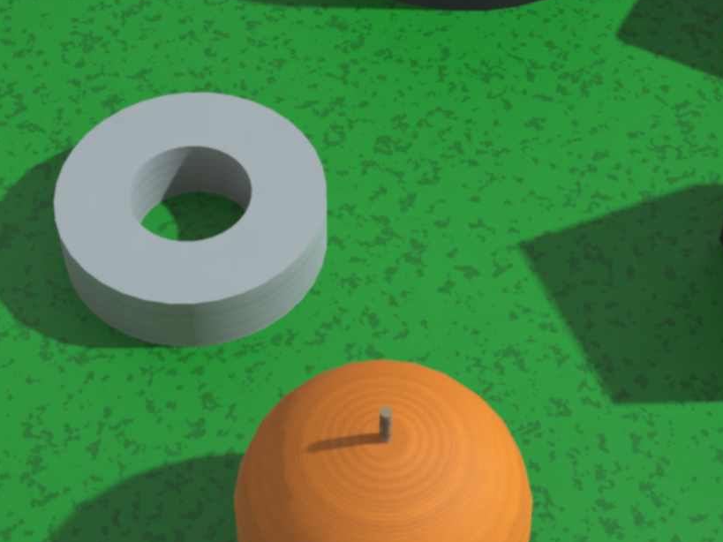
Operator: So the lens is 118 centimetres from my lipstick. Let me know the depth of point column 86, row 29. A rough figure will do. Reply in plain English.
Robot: I'd say 47 centimetres.
